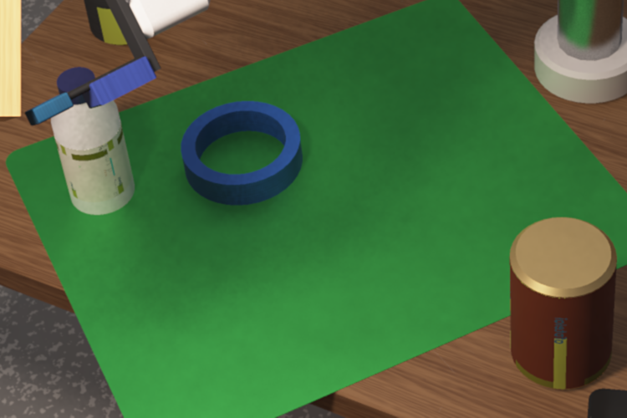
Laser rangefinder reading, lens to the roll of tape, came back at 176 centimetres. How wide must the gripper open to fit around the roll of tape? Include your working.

Distance from the camera: about 176.0 cm (from the question)
Edges: (184, 164), (300, 141)
Size in pixels = sqrt((300 - 184)^2 + (164 - 141)^2) = 118 px
Focal length: about 1650 px
Physical size = distance from the camera * size in pixels / focal length = 176.0 * 118 / 1650 = 12.6 cm
